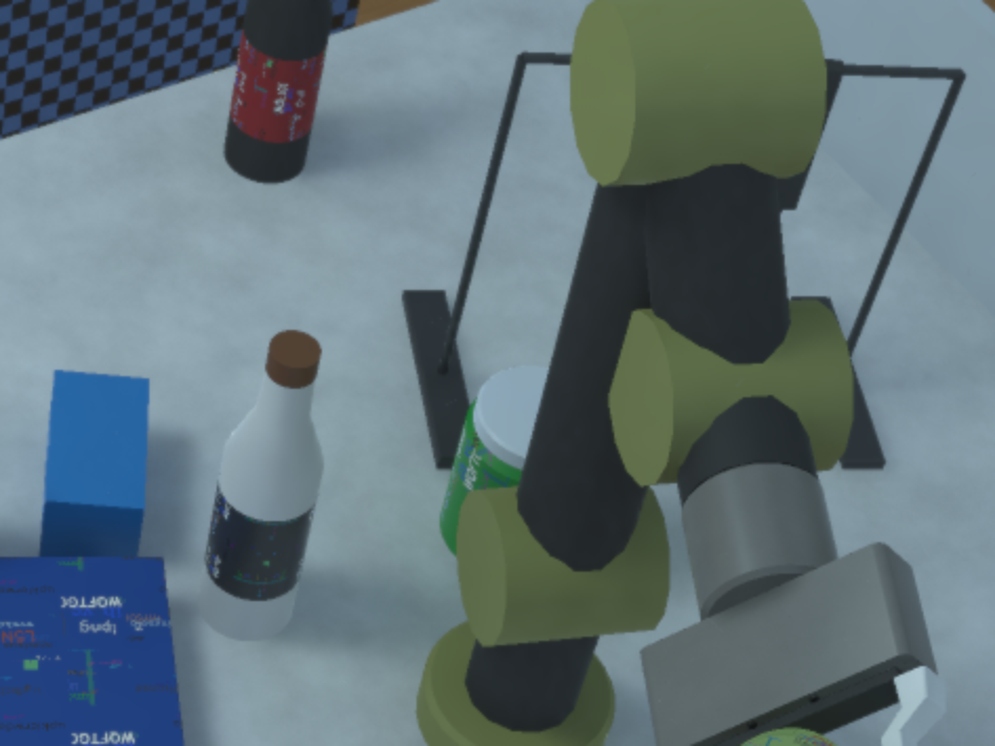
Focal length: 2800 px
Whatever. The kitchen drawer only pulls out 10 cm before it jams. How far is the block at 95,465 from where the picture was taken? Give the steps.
Real size ≈ 6.1 cm
Opposite edges: (47, 462), (146, 469)
Size in the image = √((146 - 47)² + (469 - 462)²) = 99 px
Depth = focal length × real size / size in the image = 2800 × 6.1 / 99 = 172.5 cm
